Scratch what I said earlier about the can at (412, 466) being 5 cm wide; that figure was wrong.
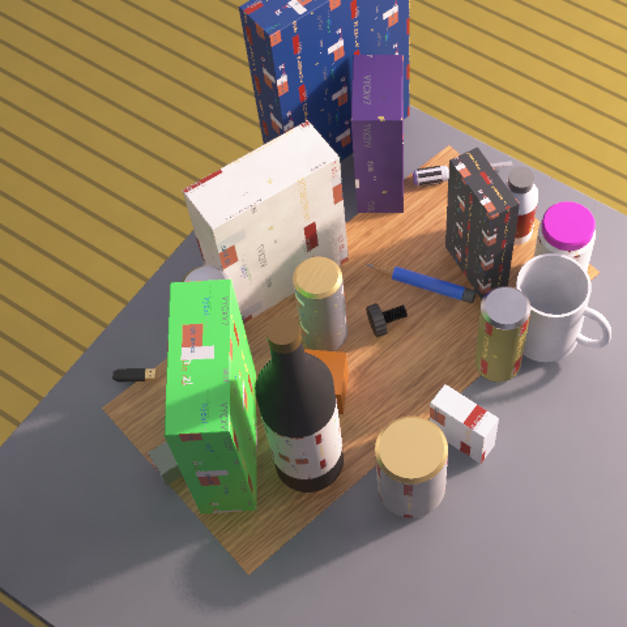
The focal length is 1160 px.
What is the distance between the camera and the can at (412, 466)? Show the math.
Actual span ≈ 6.9 cm
Endpoints: (376, 466), (446, 466)
Apparent span = 446 - 376 = 70 px
Depth = focal length × actual span / apparent span = 1160 × 6.9 / 70 = 114.3 cm
